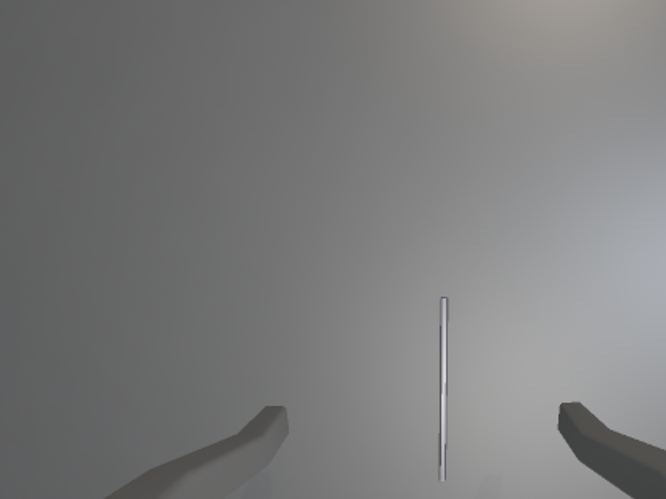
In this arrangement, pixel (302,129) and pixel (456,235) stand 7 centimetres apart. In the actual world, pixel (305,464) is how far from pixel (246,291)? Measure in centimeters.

8

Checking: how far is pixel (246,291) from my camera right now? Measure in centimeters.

18

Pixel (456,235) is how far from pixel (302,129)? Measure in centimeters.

7

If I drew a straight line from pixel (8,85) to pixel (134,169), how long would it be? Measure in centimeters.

11

